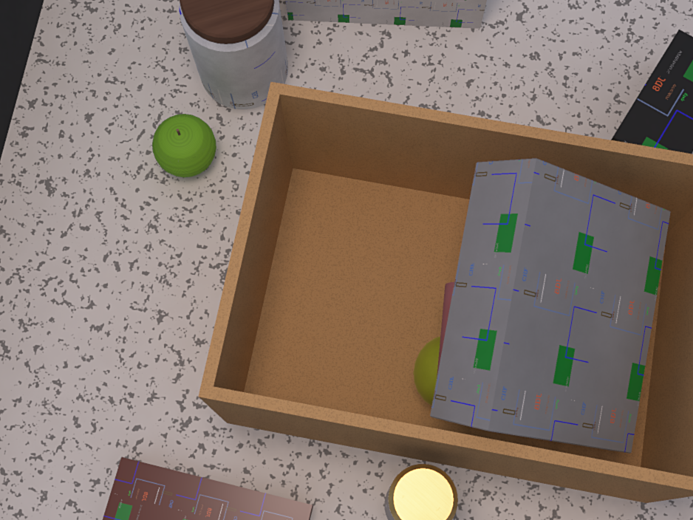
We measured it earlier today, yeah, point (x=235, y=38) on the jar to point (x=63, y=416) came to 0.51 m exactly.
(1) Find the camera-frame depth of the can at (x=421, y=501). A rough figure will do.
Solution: ~1.05 m
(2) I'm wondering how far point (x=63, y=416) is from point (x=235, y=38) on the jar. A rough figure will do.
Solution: 0.51 m
